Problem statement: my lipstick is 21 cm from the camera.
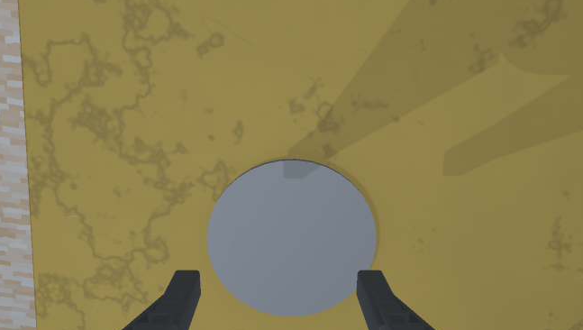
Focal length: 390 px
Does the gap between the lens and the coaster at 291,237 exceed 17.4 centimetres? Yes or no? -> yes
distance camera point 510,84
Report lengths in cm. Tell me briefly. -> It's about 21.9 centimetres away.
